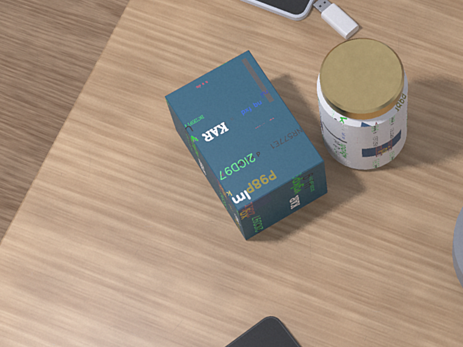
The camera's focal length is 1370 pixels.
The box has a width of 3.4 inches.
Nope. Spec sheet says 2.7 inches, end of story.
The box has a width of 2.7 inches.
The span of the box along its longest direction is 4.1 inches.
